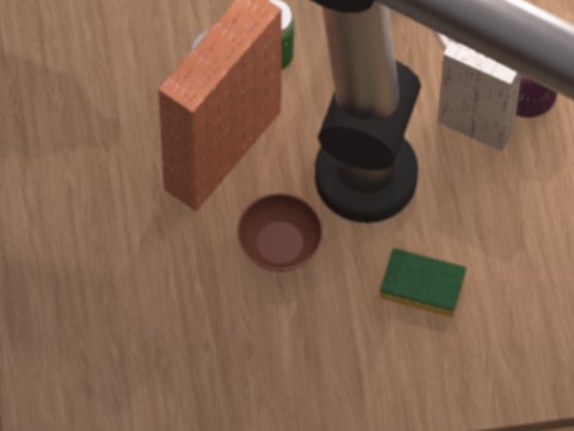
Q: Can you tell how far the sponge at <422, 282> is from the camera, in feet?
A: I'd say 15.4 feet.
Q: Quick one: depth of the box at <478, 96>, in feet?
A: Approximately 15.4 feet.
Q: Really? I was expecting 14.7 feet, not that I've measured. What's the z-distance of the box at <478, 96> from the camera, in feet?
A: I'd say 15.4 feet.
